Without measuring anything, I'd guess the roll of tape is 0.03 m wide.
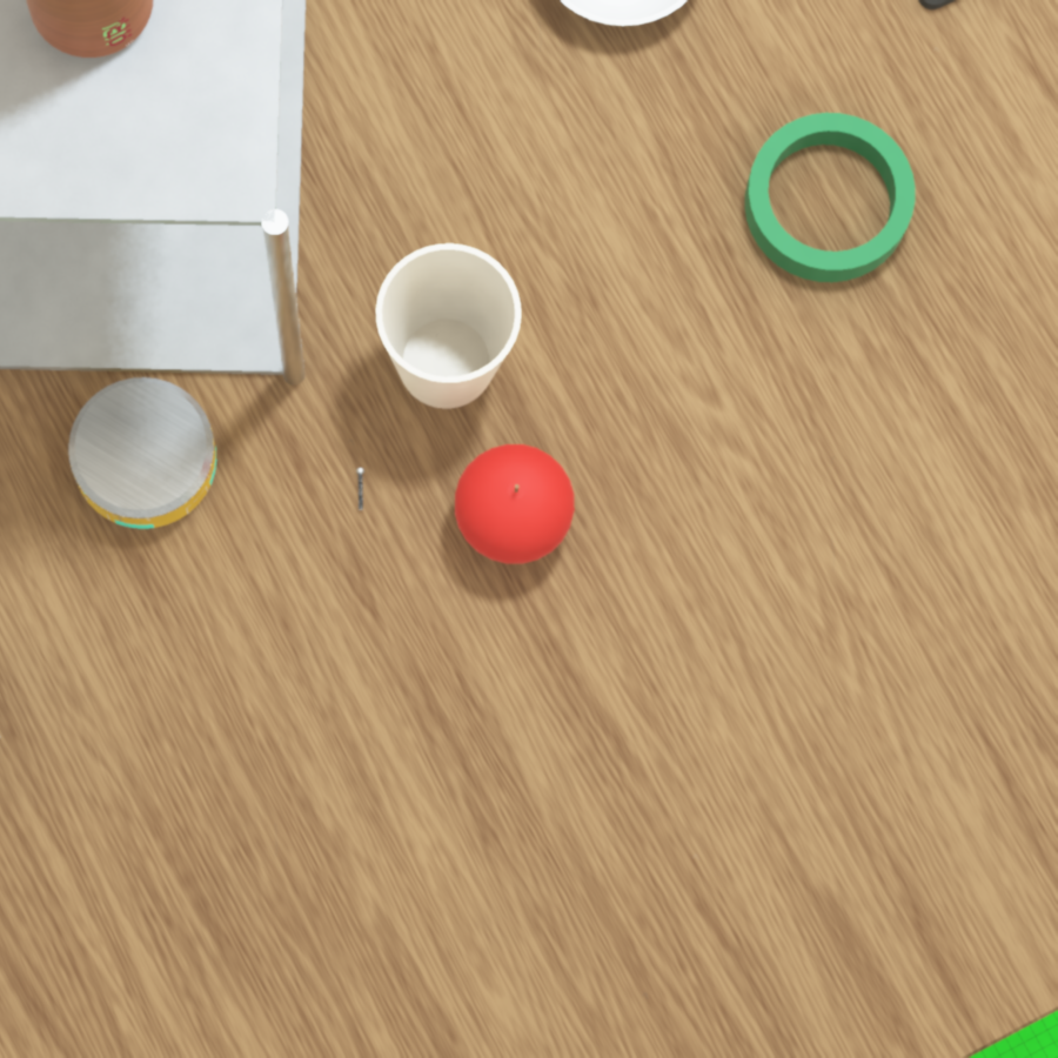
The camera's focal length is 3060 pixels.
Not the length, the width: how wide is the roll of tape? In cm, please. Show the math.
Depth ≈ 182.2 cm
Opposite edges: (754, 160), (903, 234)
Apparent size = √((903 - 754)² + (234 - 160)²) = 166 px
Real size = depth × apparent size / focal length = 182.2 × 166 / 3060 = 9.9 cm
